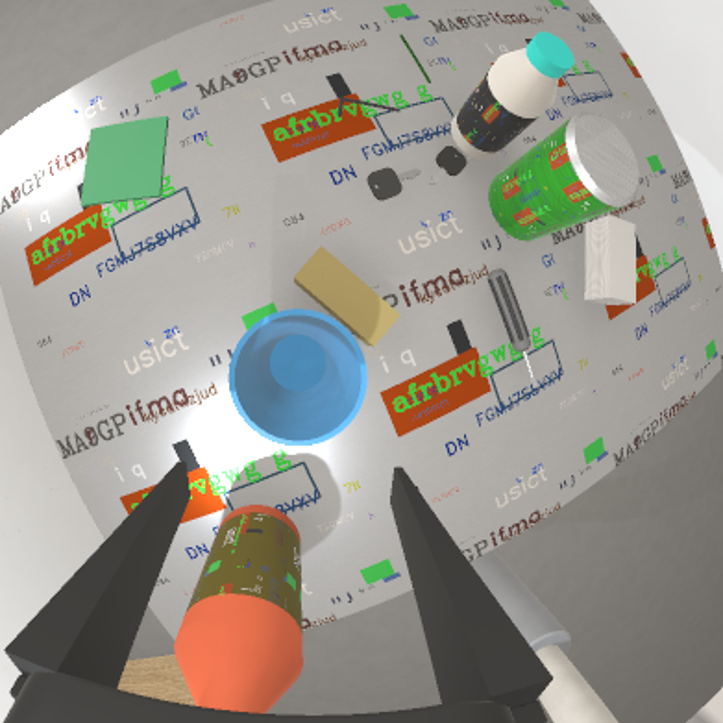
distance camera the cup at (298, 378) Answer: 29.4 cm
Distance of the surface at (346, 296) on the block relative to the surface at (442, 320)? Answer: 8.8 cm
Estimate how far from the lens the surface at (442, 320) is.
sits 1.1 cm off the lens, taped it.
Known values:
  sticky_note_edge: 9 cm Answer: It looks closer to 31.2 cm, so I'd double-check that 1.1 cm.
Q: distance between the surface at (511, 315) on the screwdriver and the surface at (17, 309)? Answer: 42.2 cm
